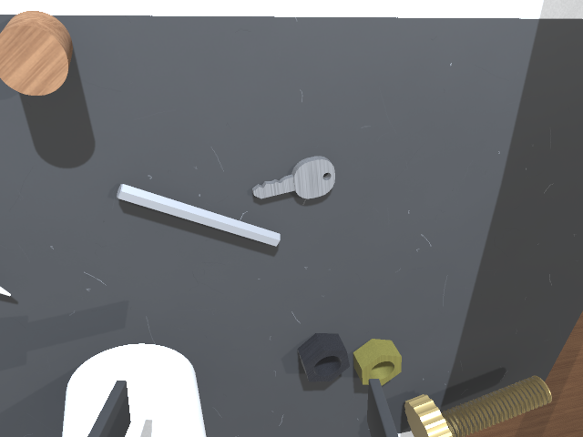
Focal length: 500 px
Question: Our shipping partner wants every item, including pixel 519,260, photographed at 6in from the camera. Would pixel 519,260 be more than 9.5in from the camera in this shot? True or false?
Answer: True.

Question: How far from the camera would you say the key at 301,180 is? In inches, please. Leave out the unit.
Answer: 8.9

